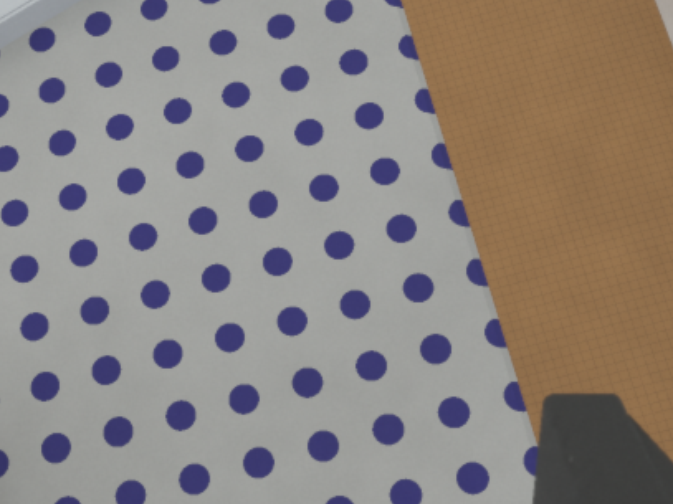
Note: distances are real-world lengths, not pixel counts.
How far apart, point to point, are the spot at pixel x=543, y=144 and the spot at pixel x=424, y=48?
Measured in 3D, the distance from the spot at pixel x=543, y=144 to the spot at pixel x=424, y=48 is 6 inches.
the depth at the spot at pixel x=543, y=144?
The spot at pixel x=543, y=144 has a depth from the camera of 50.5 inches.
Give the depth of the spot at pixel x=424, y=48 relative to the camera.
The spot at pixel x=424, y=48 sits 52.2 inches from the camera.
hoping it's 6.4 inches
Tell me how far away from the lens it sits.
The distance from the camera to the spot at pixel x=424, y=48 is 52.2 inches.
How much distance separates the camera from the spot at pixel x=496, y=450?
The distance between the lens and the spot at pixel x=496, y=450 is 13.7 inches.
